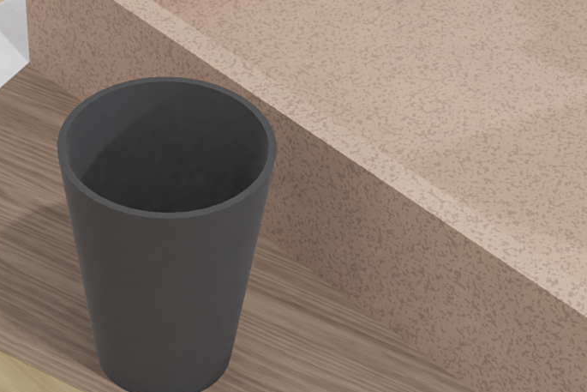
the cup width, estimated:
7.3 cm
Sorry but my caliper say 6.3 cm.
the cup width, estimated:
6.3 cm
